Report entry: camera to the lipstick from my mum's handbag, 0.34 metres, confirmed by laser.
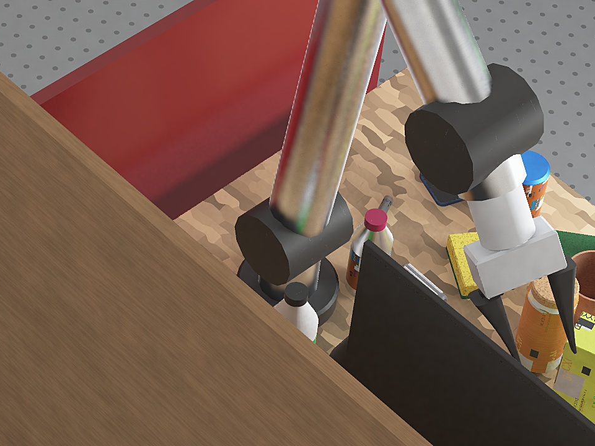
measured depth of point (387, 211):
2.93 metres.
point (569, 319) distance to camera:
2.4 metres.
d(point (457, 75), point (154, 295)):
0.41 metres.
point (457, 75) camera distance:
2.25 metres.
